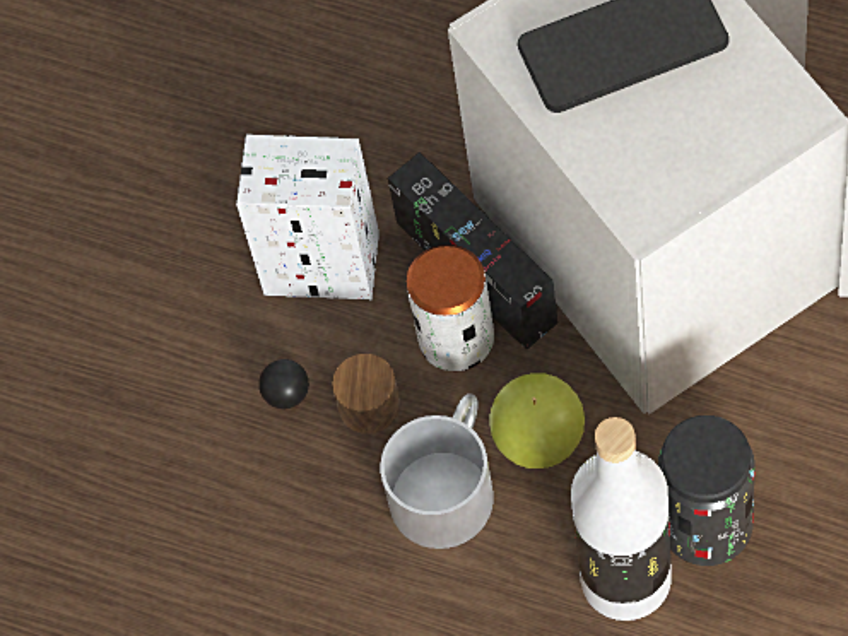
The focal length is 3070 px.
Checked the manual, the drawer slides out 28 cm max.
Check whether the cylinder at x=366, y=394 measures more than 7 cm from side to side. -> nope
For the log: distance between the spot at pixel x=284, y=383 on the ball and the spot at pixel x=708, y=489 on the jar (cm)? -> 40 cm
